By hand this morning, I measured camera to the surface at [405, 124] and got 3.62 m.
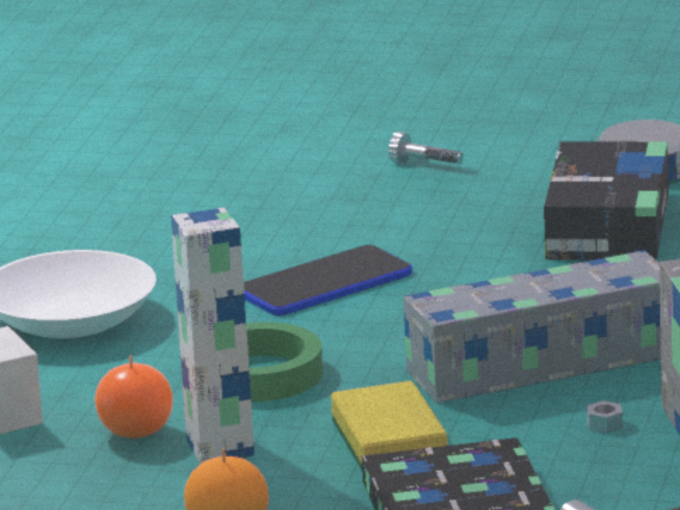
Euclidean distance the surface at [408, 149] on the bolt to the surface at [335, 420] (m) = 0.55
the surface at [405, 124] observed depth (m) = 3.62
